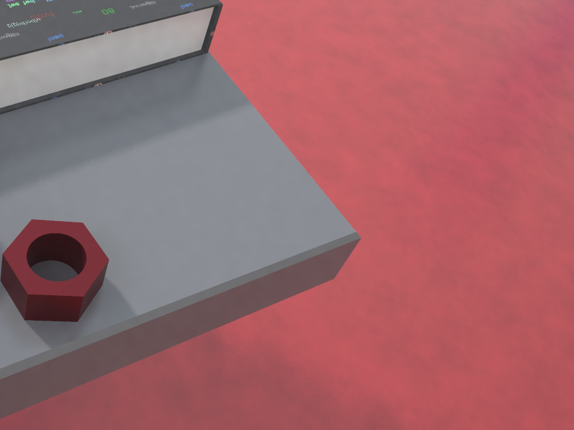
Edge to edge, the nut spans 2.9 cm.
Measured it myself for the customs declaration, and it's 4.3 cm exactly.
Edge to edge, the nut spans 4.3 cm.
